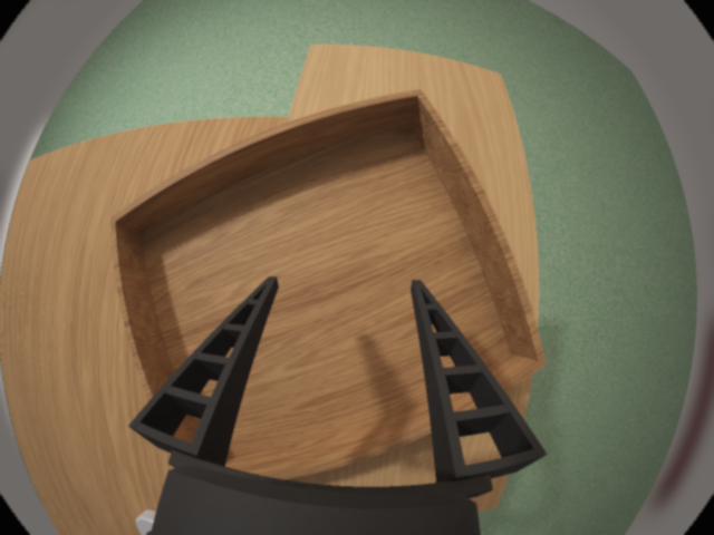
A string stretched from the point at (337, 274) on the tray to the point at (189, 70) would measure 90.1 inches.
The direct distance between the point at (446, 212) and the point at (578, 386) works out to 69 inches.
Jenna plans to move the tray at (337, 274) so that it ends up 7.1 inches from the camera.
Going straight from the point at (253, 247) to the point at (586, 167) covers 86.9 inches.
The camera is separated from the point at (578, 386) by 43.1 inches.
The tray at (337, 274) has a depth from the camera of 7.7 inches.
